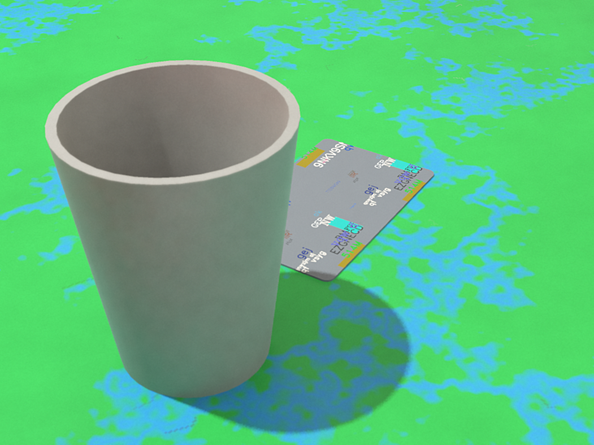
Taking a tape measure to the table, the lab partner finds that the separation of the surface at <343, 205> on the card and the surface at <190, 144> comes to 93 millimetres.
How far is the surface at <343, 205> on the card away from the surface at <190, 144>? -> 93 millimetres
